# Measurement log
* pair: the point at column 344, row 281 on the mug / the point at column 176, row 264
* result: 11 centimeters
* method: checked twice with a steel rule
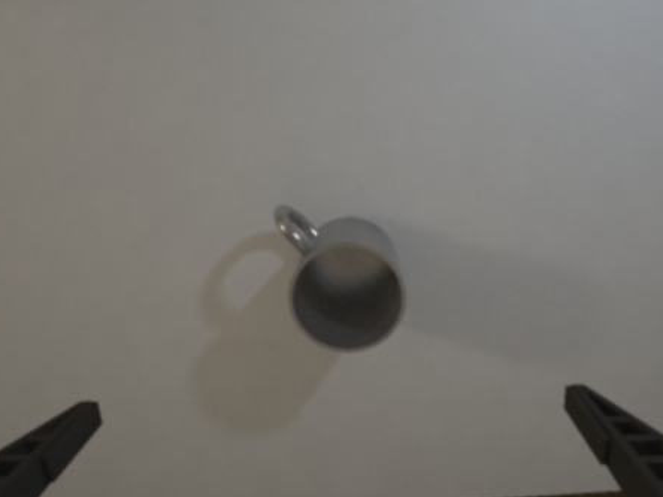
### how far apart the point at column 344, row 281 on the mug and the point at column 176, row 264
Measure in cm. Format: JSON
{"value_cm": 11}

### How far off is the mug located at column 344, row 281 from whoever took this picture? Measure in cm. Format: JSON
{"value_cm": 31.9}

